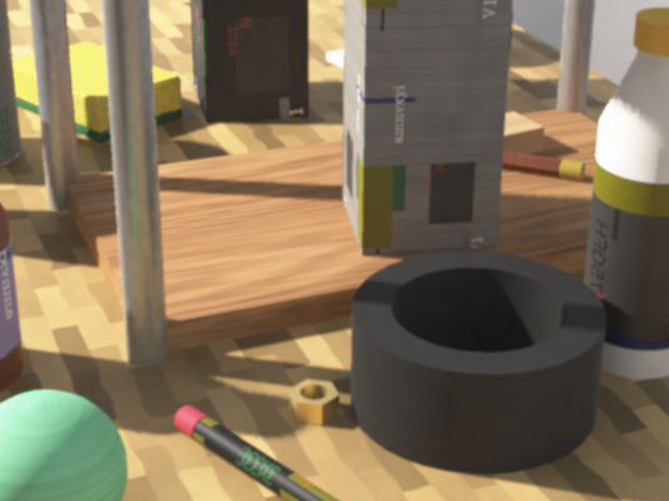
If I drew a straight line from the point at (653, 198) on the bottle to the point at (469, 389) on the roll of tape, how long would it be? approx 12.3cm
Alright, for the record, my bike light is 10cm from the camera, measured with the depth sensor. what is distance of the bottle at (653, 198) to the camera 59cm or so.
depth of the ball I'd say 47.1cm.
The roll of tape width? Approximately 10.5cm.
